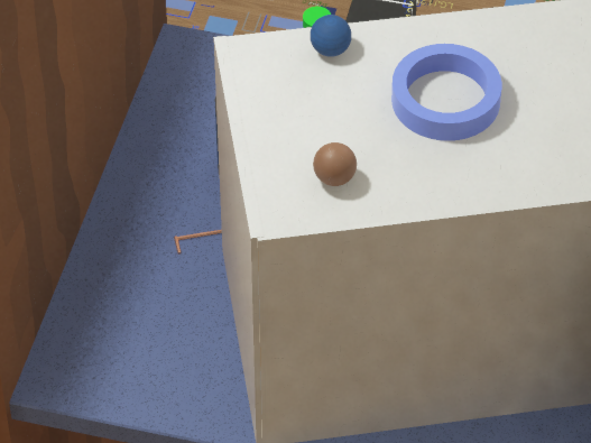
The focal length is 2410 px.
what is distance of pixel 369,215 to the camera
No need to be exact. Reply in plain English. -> The depth is 7 feet.
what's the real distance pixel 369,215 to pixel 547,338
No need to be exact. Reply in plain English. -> 1 foot or so.
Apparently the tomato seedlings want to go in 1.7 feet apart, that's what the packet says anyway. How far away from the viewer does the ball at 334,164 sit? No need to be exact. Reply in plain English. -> Maybe 7 feet.
